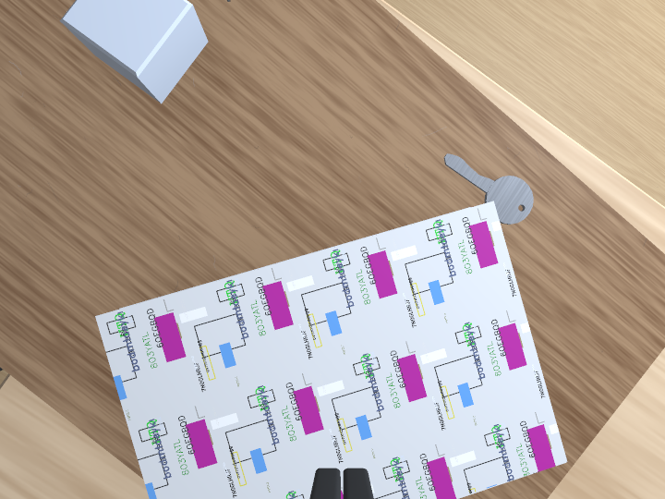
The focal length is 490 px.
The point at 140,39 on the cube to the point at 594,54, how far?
Somewhere around 112.9 centimeters.
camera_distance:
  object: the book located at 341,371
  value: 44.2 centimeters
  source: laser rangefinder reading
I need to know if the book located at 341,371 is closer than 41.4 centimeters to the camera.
no
